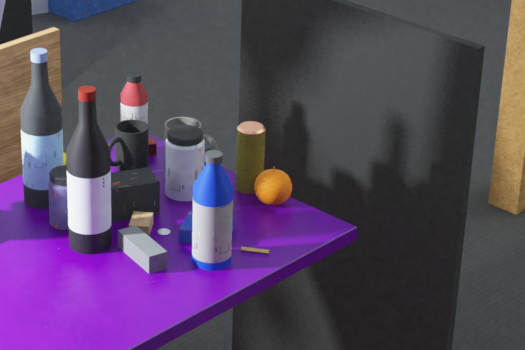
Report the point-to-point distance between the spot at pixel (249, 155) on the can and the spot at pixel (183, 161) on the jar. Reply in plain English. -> Straight-line distance, the spot at pixel (249, 155) on the can to the spot at pixel (183, 161) on the jar: 0.13 m.
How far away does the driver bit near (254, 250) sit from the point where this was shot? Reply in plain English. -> The range from the camera to the driver bit near (254, 250) is 2.64 m.
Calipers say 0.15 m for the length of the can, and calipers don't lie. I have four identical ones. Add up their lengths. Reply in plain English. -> It works out to 0.6 m.
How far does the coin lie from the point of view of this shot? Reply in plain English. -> Measured from the camera, the coin is 2.87 m away.
